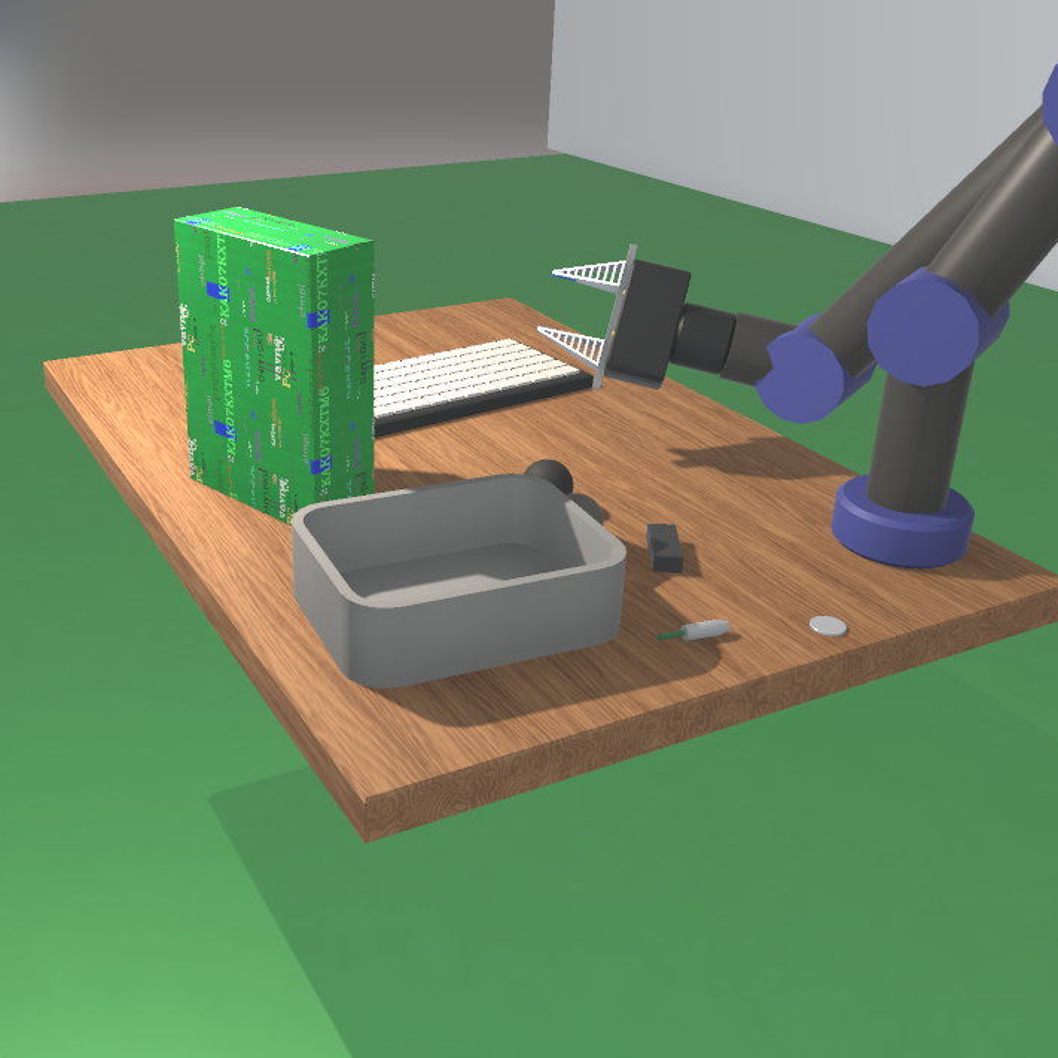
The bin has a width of 209 millimeters.
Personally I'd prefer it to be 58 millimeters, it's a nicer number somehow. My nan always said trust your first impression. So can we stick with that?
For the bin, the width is 209 millimeters.
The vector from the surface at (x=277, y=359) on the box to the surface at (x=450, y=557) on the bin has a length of 185 millimeters.
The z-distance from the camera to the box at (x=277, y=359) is 913 millimeters.
